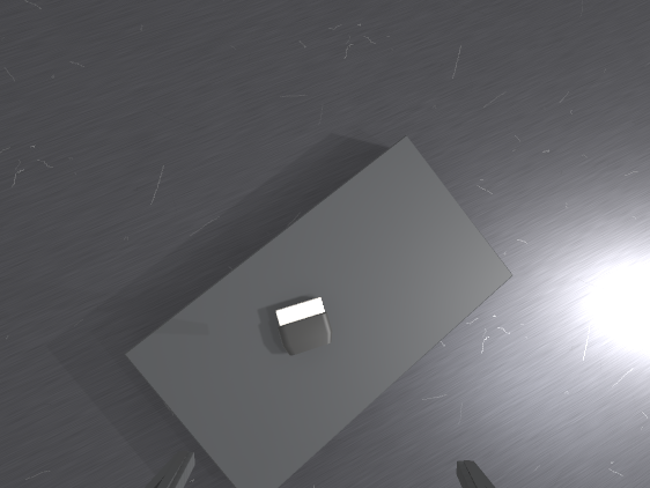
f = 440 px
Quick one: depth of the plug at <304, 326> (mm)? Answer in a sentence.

I'd say 252 millimetres.

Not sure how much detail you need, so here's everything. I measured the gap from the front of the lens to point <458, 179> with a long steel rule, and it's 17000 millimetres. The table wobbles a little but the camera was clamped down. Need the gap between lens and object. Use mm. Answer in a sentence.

That 17000 millimetres doesn't fit this picture. I'd estimate 316 millimetres.

